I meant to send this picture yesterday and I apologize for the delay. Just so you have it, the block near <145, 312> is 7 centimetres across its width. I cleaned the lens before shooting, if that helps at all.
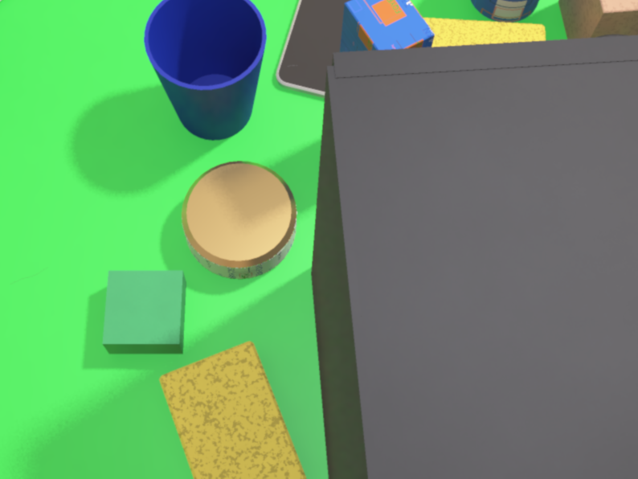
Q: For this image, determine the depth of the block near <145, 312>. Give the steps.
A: Physical size ≈ 7.0 cm (from the question)
Opposite edges: (105, 311), (184, 312)
Size in the image = √((184 − 105)² + (312 − 311)²) = 79 px
Focal length ≈ 1010 px
Distance from the camera = focal length × physical size / size in the image = 1010 × 7.0 / 79 = 89.5 cm
